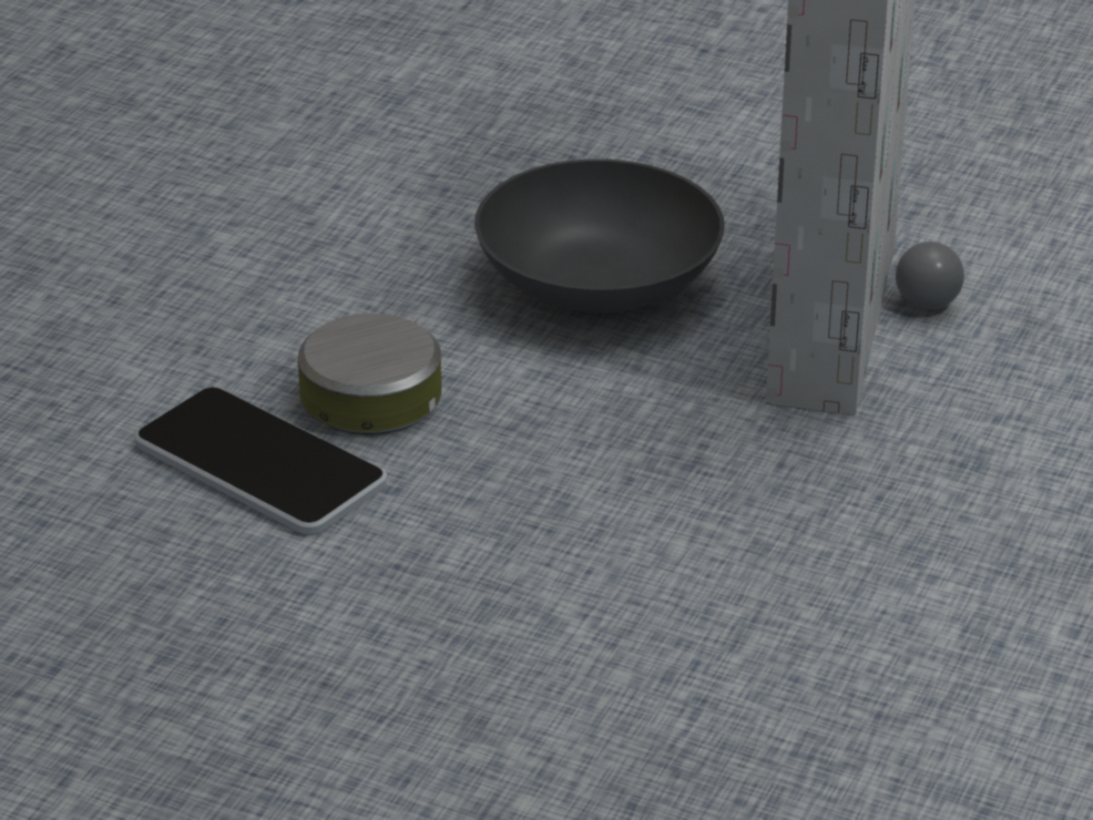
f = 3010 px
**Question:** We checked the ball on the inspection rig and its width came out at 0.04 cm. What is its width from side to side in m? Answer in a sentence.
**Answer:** 0.04 cm can't be right. It looks like about 0.04 meters.

